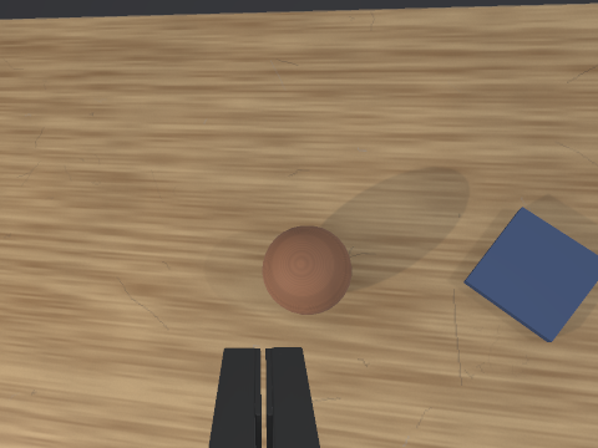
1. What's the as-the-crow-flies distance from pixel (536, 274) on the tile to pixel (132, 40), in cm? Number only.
26.1
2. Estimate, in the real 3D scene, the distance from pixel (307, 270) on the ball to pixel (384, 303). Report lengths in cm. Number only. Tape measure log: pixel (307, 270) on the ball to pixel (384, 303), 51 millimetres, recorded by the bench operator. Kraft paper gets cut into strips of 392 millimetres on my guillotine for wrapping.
5.1
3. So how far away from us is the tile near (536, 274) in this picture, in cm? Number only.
24.4
